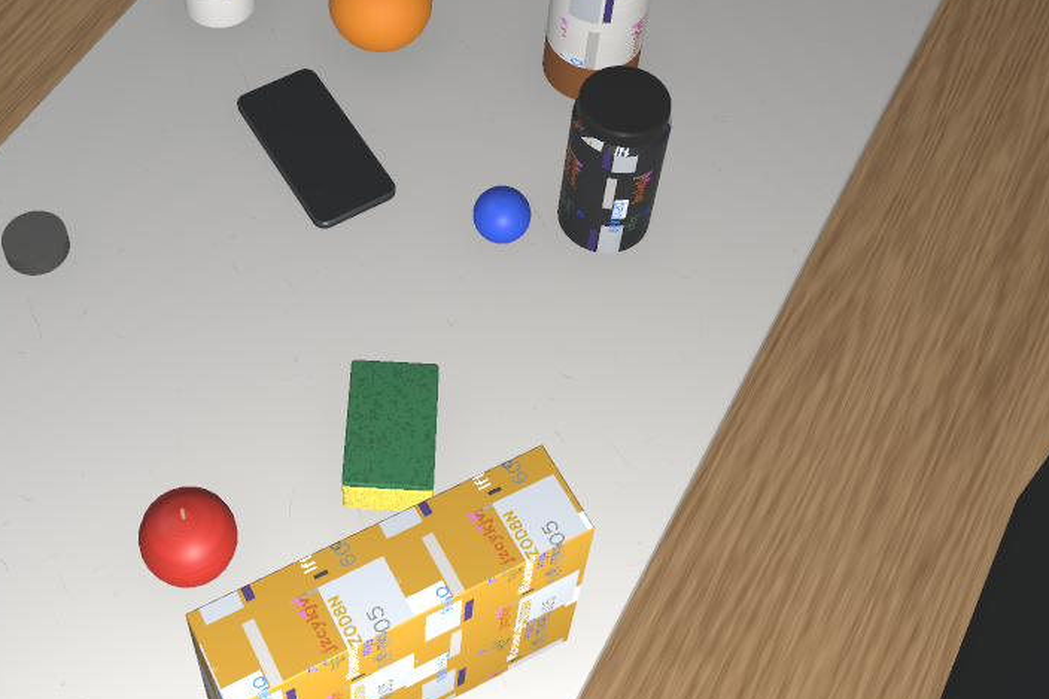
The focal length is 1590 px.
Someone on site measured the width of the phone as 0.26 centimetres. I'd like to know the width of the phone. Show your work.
0.26 centimetres can't be right, so I'll go by the picture.
Distance ≈ 122.9 cm
Edge pixels: (279, 171), (351, 124)
Apparent span = √((351 - 279)² + (171 - 124)²) = 86 px
Actual span = distance · apparent span / focal length = 122.9 · 86 / 1590 = 6.6 cm
